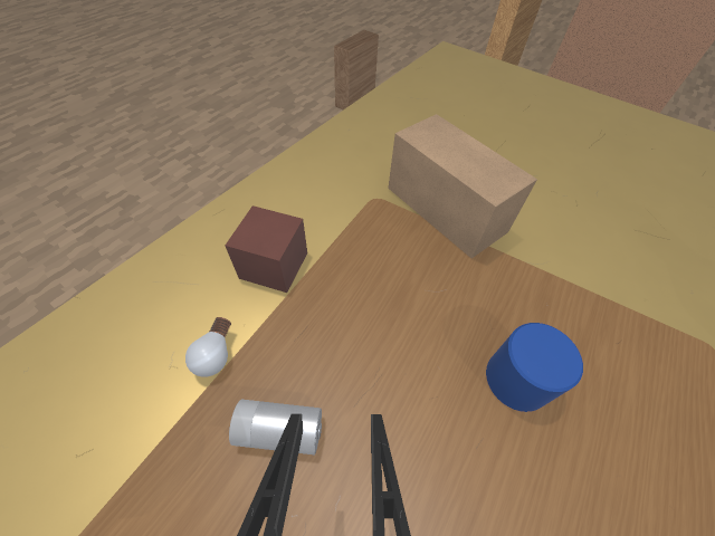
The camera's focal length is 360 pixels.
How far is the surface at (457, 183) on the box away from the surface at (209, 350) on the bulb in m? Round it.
0.22
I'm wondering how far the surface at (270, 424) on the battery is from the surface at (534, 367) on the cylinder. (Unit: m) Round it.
0.16
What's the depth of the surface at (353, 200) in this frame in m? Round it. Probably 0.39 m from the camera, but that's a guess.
0.36
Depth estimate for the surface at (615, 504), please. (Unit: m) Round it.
0.21
